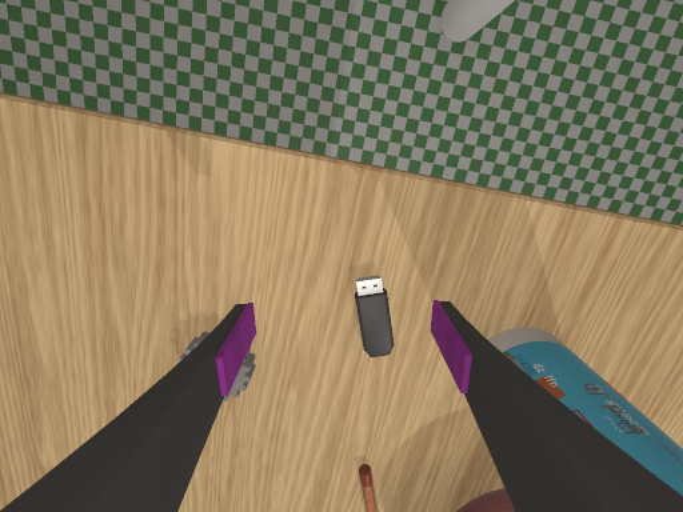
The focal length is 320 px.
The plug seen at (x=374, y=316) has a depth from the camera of 7 inches.
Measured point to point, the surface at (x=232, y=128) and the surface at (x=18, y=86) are 20 inches apart.
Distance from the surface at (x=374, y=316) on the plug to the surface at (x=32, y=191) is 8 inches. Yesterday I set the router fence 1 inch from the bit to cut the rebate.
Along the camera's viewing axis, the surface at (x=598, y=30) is 31 inches out.
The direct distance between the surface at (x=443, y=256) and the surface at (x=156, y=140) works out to 7 inches.
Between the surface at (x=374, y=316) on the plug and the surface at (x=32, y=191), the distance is 8 inches.
